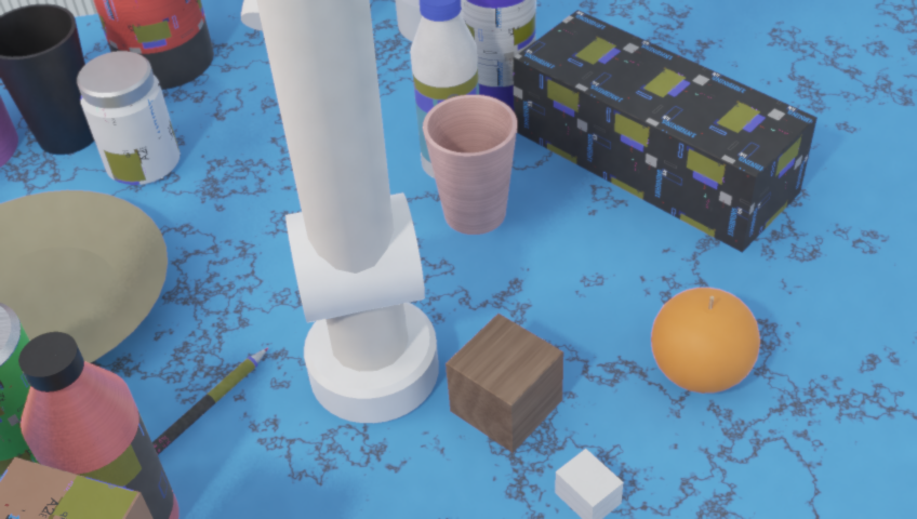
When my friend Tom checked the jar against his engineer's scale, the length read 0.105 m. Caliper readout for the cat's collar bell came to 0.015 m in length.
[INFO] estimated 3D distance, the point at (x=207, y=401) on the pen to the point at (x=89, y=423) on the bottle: 0.16 m
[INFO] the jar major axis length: 0.105 m
